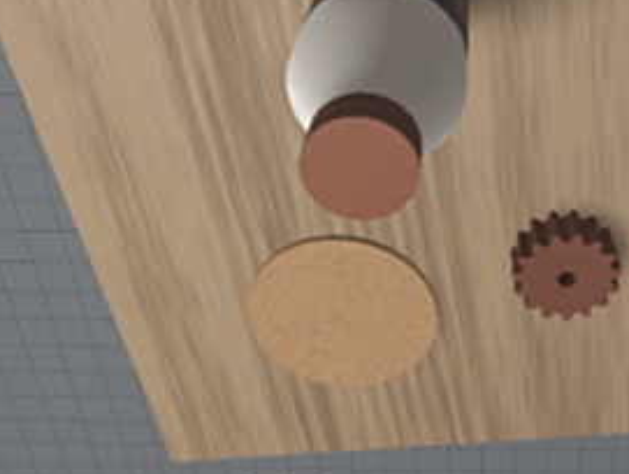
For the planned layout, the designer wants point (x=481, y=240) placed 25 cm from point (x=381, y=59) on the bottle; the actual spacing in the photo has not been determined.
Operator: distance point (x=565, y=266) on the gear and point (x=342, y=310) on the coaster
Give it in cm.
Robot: I'd say 11 cm.
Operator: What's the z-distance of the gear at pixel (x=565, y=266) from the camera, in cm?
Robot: I'd estimate 39 cm.
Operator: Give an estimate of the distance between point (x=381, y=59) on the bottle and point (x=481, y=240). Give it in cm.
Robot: Looks like 19 cm.
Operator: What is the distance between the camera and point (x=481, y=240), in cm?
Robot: 41 cm.
